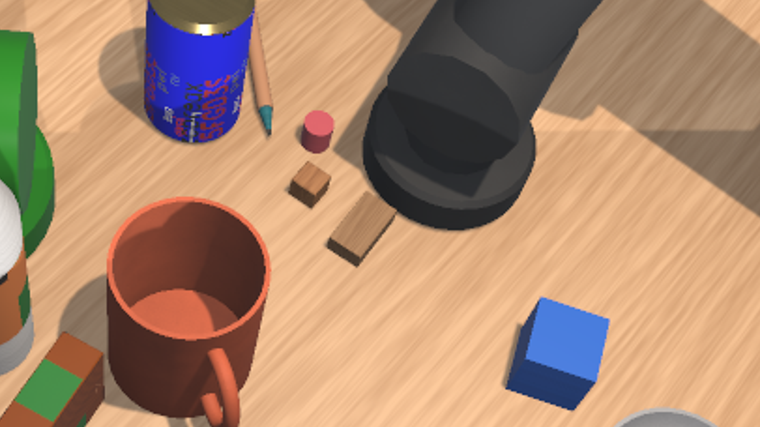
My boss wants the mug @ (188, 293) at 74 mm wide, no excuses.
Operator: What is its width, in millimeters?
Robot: Maybe 86mm.
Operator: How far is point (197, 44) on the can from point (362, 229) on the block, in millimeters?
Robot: Around 163mm.
